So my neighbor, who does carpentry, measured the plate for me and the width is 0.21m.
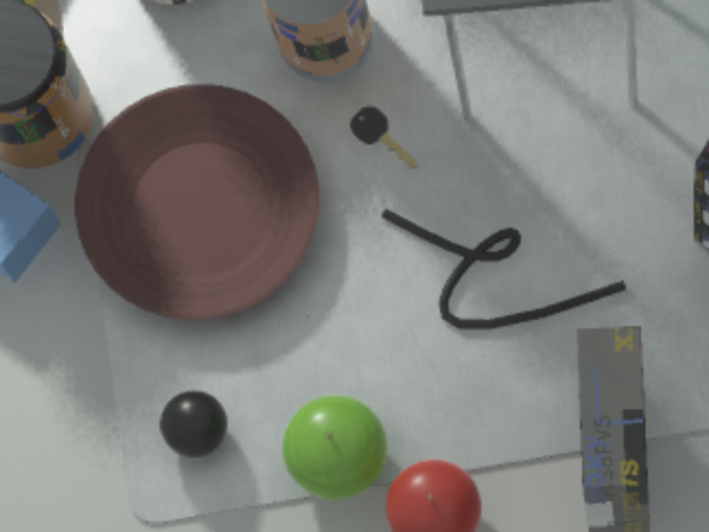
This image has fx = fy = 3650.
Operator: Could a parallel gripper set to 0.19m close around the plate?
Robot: nope
